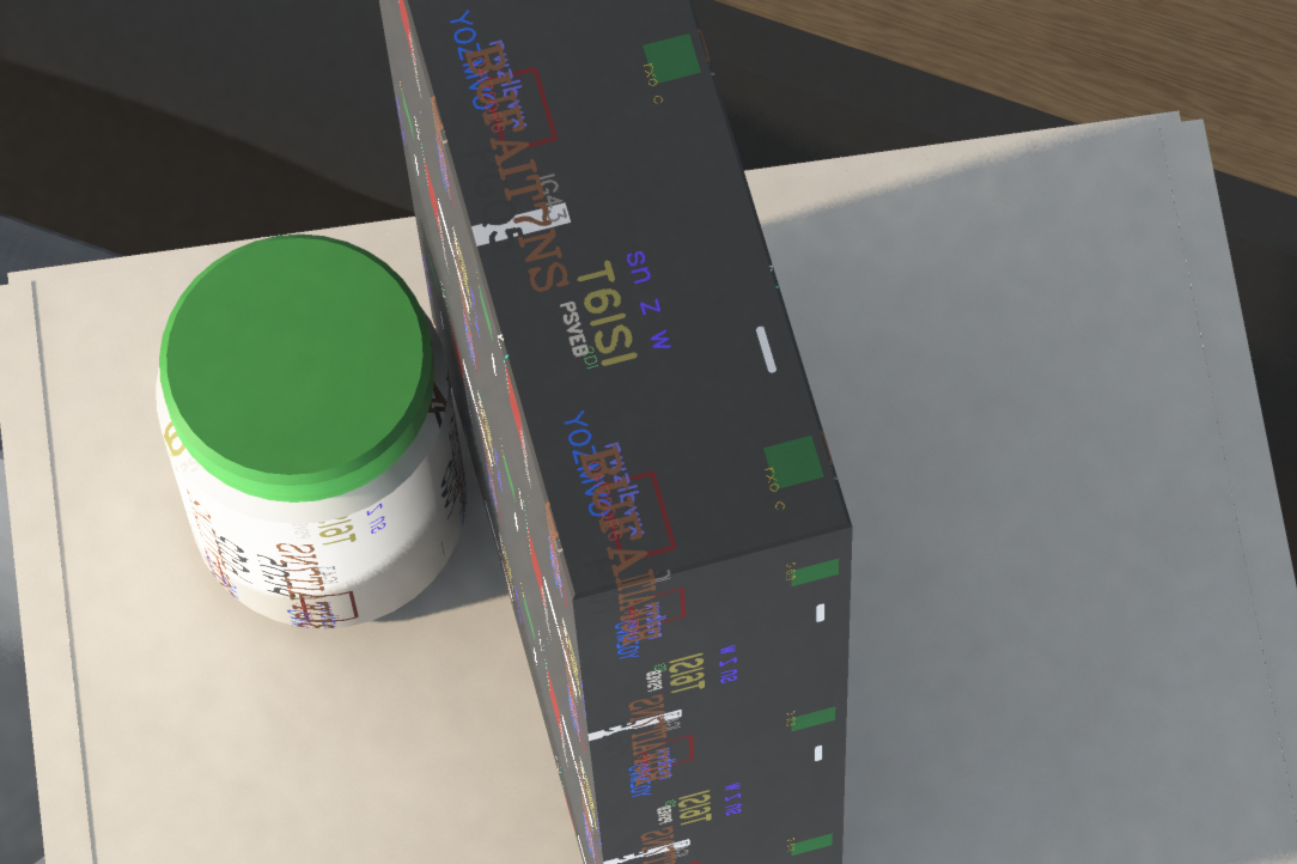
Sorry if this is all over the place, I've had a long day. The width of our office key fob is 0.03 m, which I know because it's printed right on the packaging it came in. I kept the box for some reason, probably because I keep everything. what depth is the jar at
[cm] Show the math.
Actual size ≈ 6.9 cm
Endpoints: (172, 466), (451, 396)
Size in pixels = √((451 - 172)² + (466 - 396)²) = 288 px
Focal length ≈ 5110 px
Distance from the camera = focal length · actual size / size in pixels = 5110 · 6.9 / 288 = 122.4 cm
